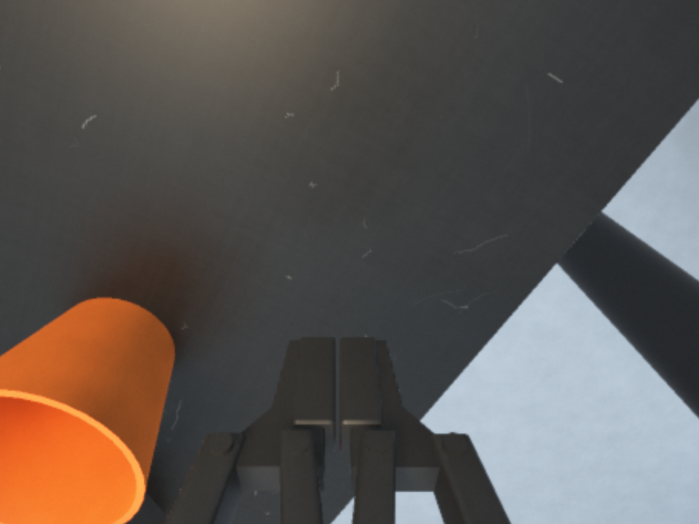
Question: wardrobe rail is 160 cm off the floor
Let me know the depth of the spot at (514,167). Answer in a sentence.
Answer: Along the camera's viewing axis, the spot at (514,167) is 19.2 cm out.

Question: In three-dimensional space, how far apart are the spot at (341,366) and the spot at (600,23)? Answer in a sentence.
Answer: In the real scene, the spot at (341,366) and the spot at (600,23) are separated by 15.8 cm, point to point.

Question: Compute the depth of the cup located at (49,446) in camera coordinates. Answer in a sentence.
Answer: The depth of the cup located at (49,446) is 20.5 cm.

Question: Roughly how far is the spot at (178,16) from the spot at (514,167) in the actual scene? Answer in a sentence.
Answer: As the crow flies, the spot at (178,16) to the spot at (514,167) is 14.4 cm.

